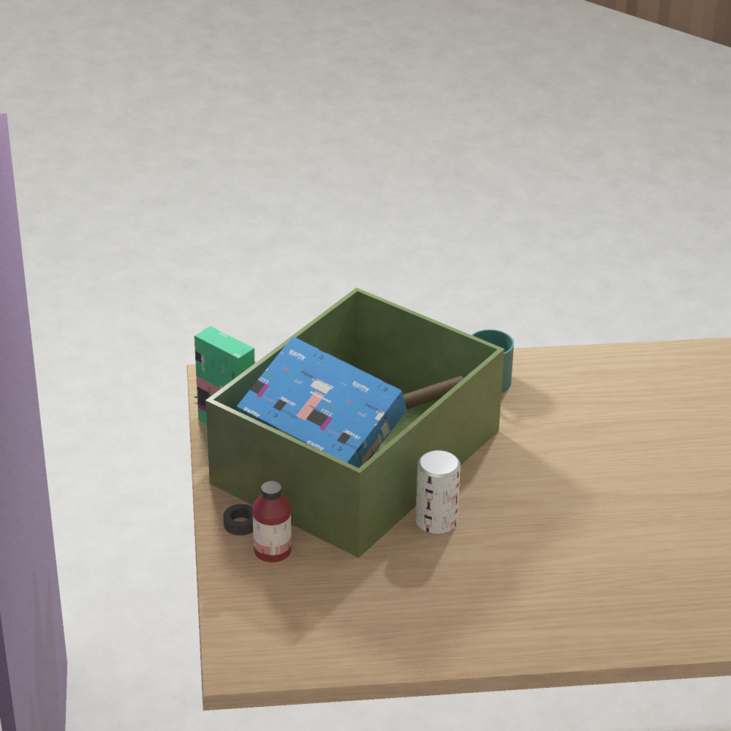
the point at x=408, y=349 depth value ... 3.28m
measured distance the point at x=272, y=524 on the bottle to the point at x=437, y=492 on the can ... 0.26m
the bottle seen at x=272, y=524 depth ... 2.94m
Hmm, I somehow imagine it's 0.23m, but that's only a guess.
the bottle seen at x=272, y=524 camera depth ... 2.94m
